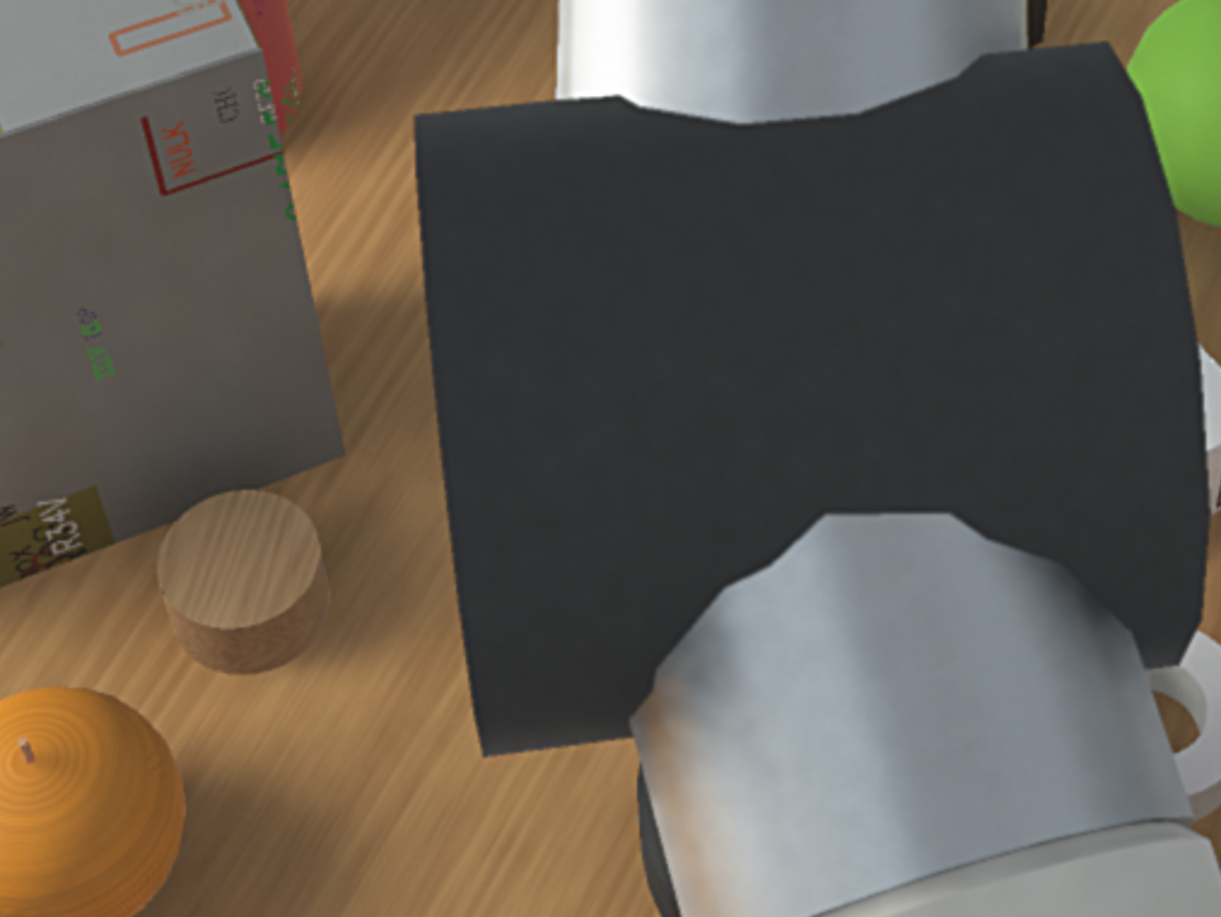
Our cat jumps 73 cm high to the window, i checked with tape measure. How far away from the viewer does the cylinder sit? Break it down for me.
Physical span ≈ 4.6 cm
Opposite edges: (166, 606), (323, 557)
Span in pixels = √((323 - 166)² + (606 - 557)²) = 164 px
Focal length ≈ 2890 px
Depth = focal length × physical span / span in pixels = 2890 × 4.6 / 164 = 81.1 cm
